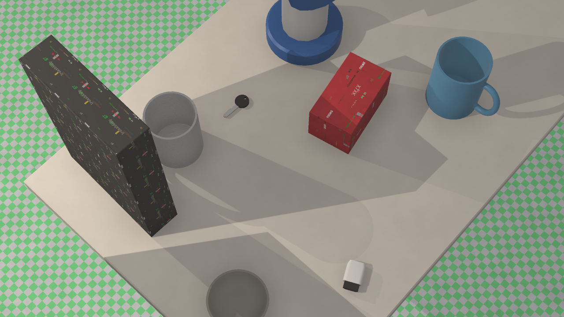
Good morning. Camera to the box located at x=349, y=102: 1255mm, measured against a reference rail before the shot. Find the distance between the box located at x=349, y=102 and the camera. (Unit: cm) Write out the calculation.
Depth ≈ 125.5 cm (as stated)
No estimate is needed, so the answer is 125.5 cm.
